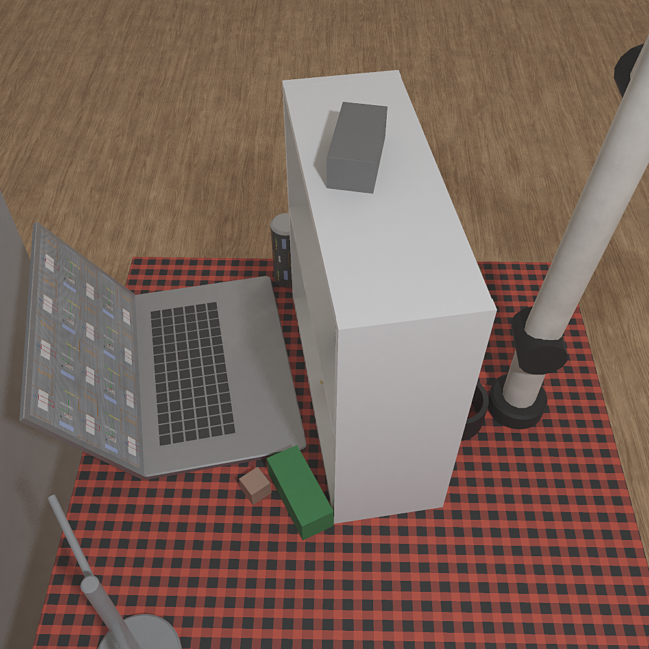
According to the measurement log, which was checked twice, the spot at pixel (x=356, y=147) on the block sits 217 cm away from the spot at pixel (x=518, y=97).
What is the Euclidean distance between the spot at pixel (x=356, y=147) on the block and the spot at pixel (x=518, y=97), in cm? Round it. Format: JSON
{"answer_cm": 217}
